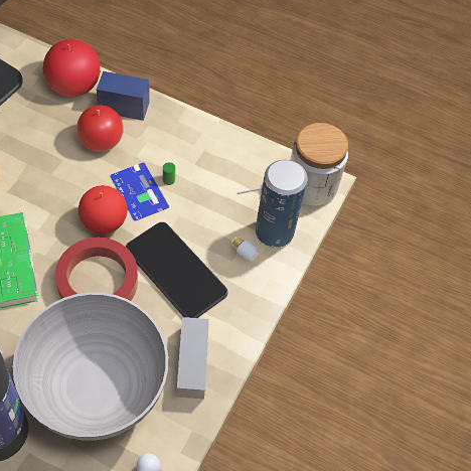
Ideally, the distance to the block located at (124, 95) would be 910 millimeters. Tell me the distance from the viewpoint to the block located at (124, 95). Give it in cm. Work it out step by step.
Real span ≈ 7.7 cm
Edges: (97, 90), (149, 100)
Span in pixels = √((149 − 97)² + (100 − 90)²) = 53 px
Focal length ≈ 860 px
Distance from the camera = focal length × real span / span in pixels = 860 × 7.7 / 53 = 124.9 cm
